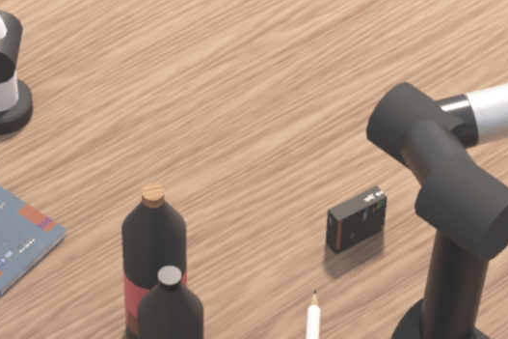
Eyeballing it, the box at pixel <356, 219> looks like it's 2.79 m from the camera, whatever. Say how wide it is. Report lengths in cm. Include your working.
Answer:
Depth ≈ 308.1 cm
Edges: (326, 234), (386, 204)
Span in the image = √((386 - 326)² + (234 - 204)²) = 67 px
Focal length ≈ 2100 px
True span = depth × span in the image / focal length = 308.1 × 67 / 2100 = 9.8 cm
